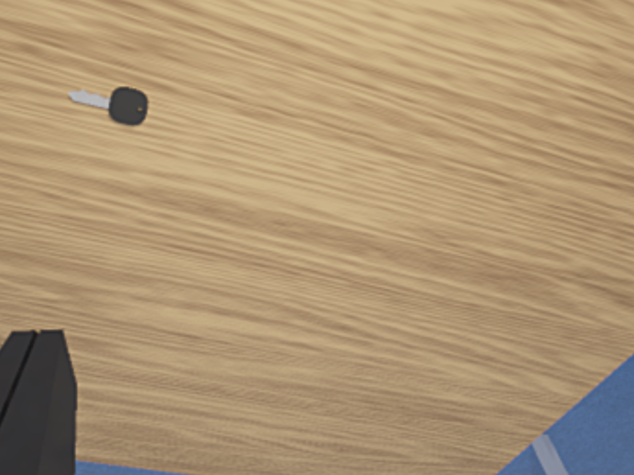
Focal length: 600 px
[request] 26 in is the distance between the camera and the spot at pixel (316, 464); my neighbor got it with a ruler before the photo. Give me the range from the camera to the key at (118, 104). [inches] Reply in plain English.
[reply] It's 14 in away.
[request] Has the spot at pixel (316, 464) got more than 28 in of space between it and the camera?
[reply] No.
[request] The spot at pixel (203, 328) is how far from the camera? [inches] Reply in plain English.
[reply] The camera is 19.6 in from the spot at pixel (203, 328).
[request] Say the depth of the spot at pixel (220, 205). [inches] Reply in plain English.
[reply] Depth: 16.5 in.
